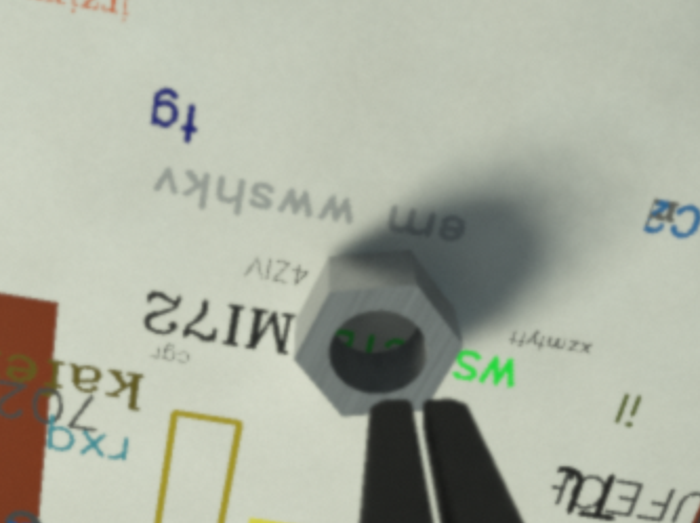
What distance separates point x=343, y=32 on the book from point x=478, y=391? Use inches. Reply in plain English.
In the real scene, point x=343, y=32 on the book and point x=478, y=391 are separated by 2.2 inches, point to point.
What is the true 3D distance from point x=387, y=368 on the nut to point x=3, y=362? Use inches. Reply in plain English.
Straight-line distance, point x=387, y=368 on the nut to point x=3, y=362: 2.2 inches.
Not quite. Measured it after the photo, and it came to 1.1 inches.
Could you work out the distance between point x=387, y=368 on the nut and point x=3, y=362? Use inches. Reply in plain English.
The distance from point x=387, y=368 on the nut to point x=3, y=362 is 1.1 inches.
